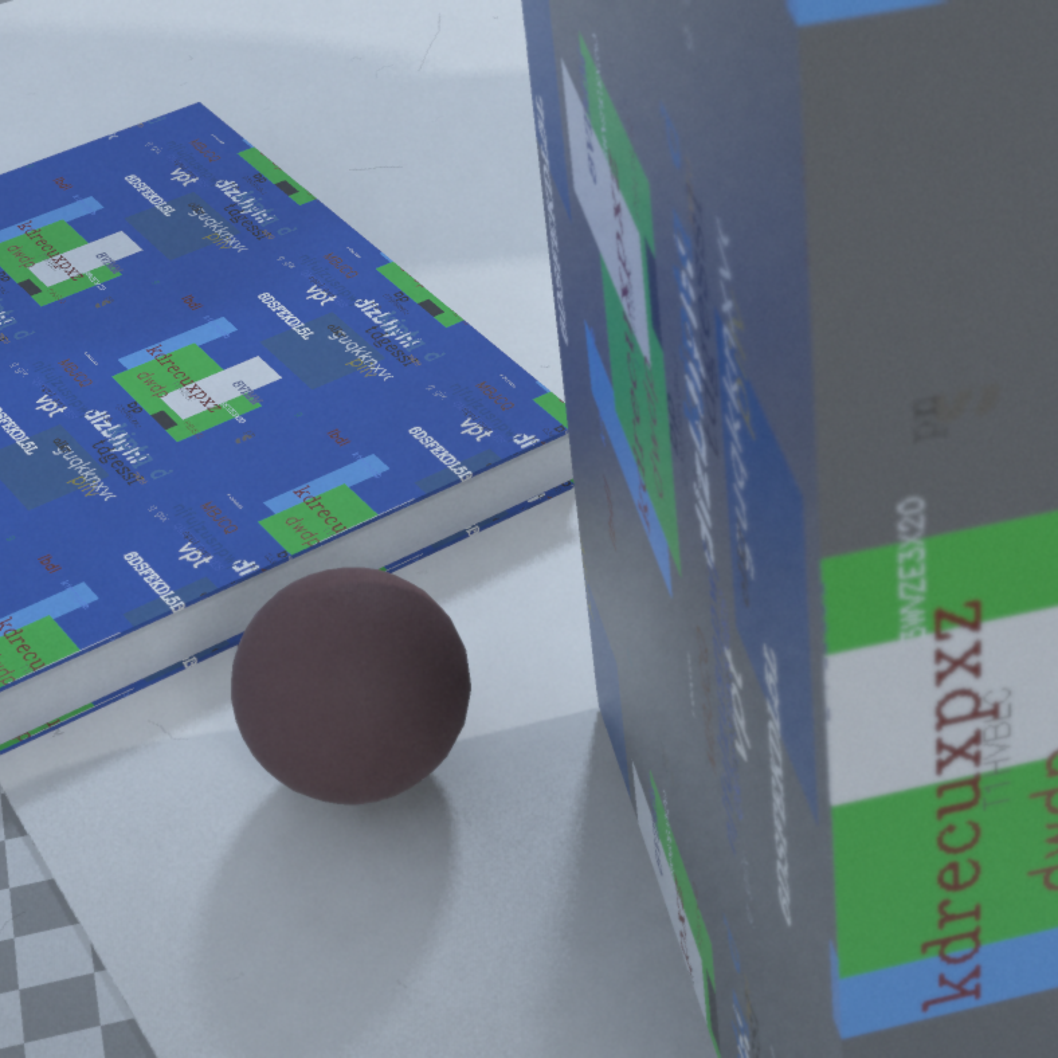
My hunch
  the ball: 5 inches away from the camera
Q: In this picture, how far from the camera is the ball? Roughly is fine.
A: 18 inches or so.
